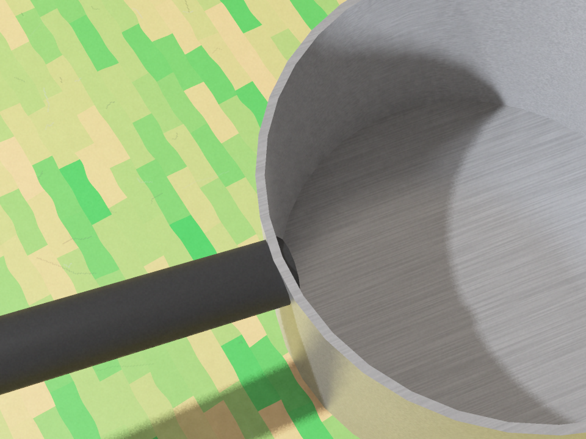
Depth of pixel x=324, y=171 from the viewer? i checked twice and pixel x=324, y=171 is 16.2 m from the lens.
16.2 m can't be right. It looks like about 16.2 inches.
